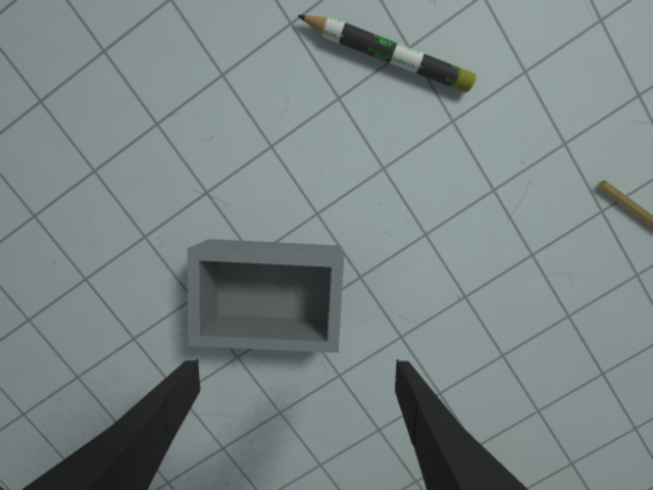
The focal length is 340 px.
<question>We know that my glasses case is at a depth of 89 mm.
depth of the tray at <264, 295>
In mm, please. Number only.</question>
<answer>240</answer>
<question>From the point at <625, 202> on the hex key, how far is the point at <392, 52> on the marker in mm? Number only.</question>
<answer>182</answer>
